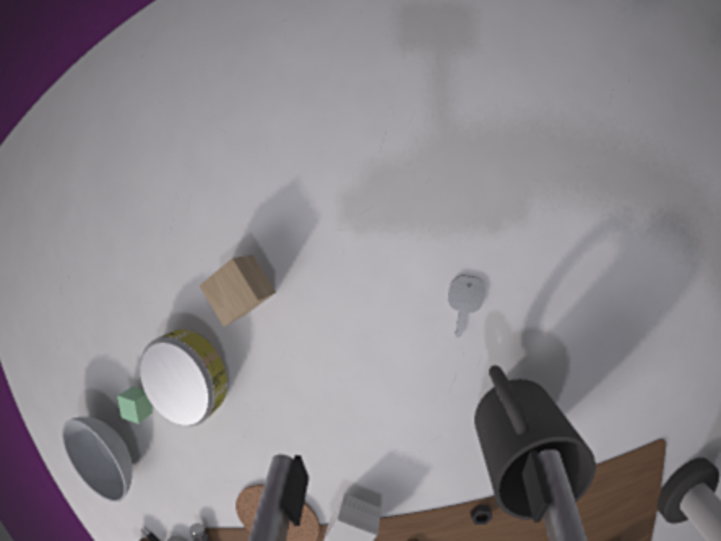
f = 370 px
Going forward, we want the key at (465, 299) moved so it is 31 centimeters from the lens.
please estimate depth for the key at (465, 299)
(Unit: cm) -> ~27 cm
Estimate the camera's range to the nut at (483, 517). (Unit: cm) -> ~28.5 cm
